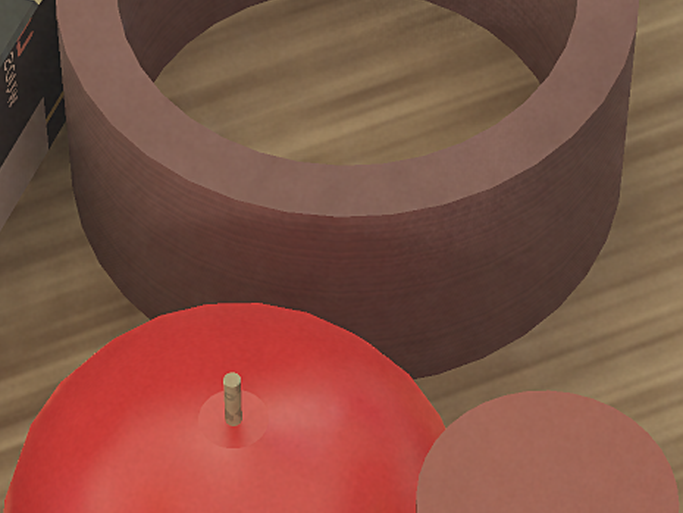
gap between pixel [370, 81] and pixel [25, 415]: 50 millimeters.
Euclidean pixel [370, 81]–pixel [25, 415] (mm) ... 50
